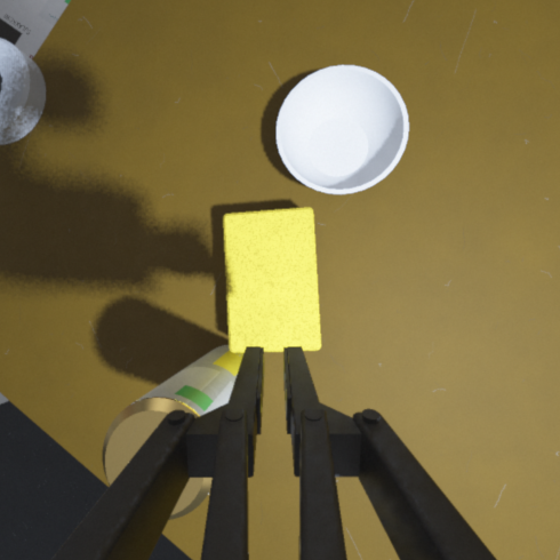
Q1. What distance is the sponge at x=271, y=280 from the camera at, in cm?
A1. ~23.3 cm.

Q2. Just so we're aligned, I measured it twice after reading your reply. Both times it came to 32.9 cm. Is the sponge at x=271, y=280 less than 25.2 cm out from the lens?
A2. No.

